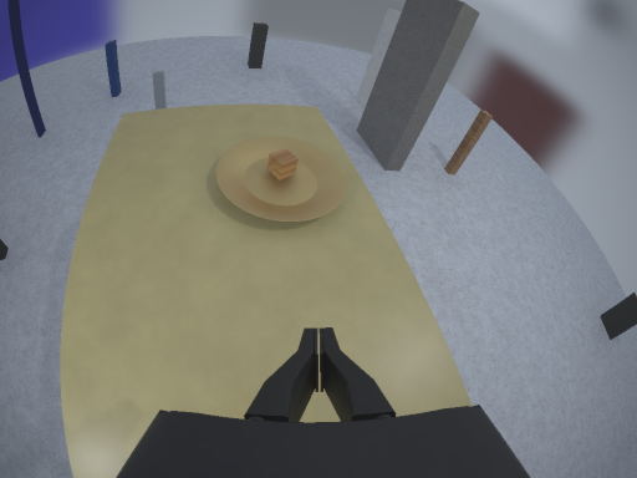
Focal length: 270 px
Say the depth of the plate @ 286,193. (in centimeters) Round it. Approximately 48 cm
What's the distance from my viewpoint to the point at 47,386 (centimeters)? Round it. Approximately 54 cm
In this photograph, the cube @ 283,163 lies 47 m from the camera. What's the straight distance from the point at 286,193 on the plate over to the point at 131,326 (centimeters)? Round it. Approximately 34 cm
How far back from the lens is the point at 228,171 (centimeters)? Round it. Approximately 47 cm
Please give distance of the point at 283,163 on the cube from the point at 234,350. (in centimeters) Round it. Approximately 32 cm
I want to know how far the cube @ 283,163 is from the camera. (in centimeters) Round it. I think there's been a mix-up: it looks like 47 cm, not 47 m.
